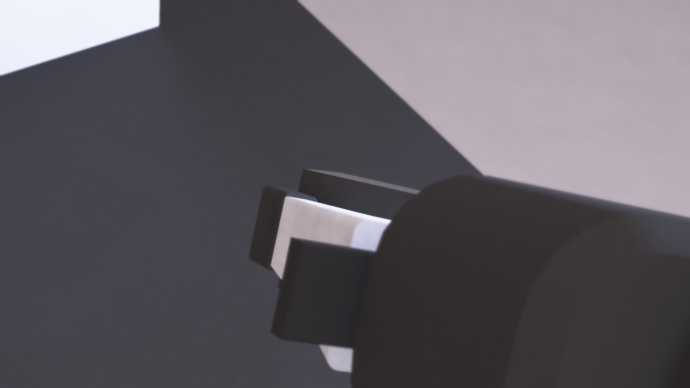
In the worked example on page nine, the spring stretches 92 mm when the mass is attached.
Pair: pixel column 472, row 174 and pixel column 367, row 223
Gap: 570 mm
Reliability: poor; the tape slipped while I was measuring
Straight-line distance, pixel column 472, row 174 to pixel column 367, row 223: 613 mm.
